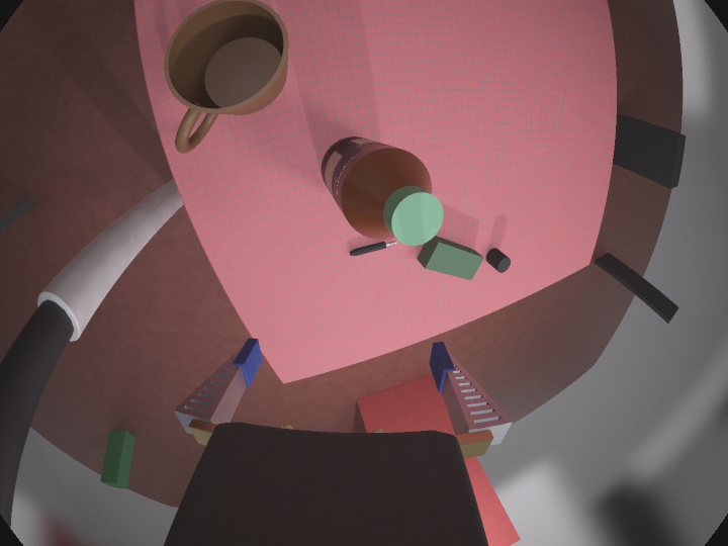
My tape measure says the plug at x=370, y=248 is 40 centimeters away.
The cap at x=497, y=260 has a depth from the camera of 46 centimeters.
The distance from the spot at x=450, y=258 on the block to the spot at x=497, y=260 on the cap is 11 centimeters.
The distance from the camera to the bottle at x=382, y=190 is 19 centimeters.
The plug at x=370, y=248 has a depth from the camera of 40 centimeters.
